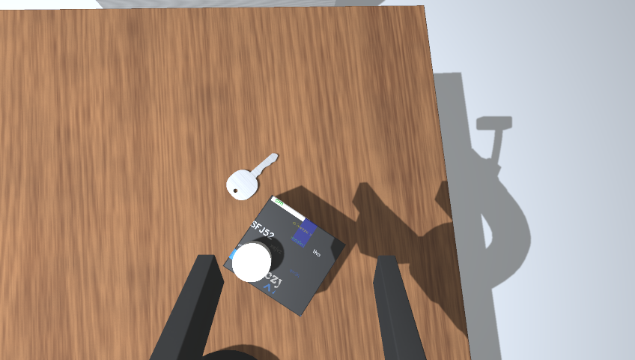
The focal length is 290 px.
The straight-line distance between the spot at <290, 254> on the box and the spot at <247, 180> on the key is 8.7 centimetres.
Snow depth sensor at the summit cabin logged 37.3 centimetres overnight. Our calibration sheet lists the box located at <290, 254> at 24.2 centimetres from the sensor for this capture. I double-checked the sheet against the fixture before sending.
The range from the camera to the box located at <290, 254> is 24.2 centimetres.
